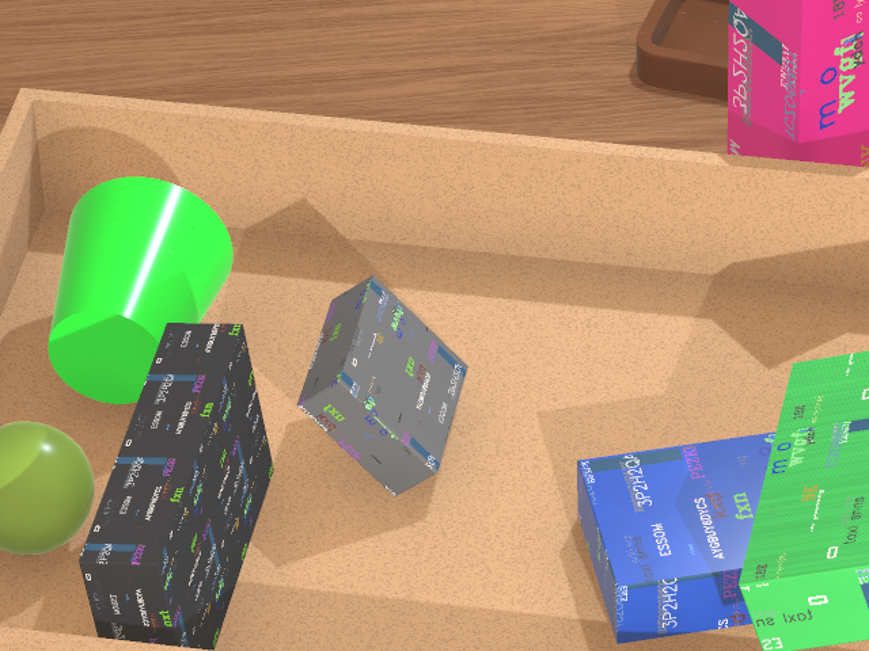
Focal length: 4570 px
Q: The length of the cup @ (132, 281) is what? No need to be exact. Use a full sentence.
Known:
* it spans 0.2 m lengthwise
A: The overall length of the cup @ (132, 281) works out to 0.2 m.
